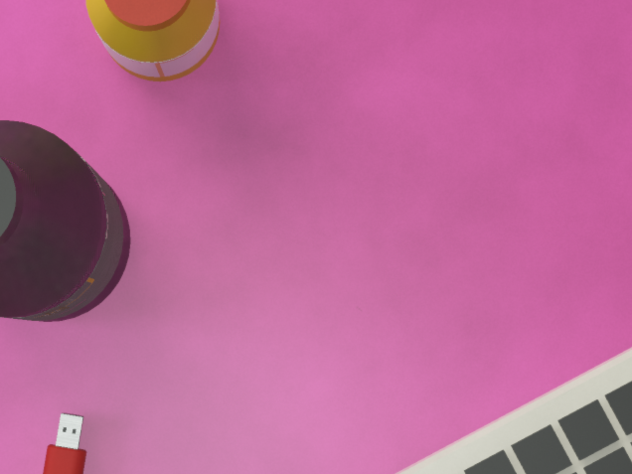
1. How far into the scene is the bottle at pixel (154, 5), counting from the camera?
Looks like 71.1 cm.
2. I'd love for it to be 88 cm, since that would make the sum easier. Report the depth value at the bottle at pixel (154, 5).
That's 71.1 cm.
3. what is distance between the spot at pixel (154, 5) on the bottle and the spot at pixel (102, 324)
Around 14.1 cm.
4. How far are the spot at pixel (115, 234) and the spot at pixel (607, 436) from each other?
Straight line: 19.4 cm.
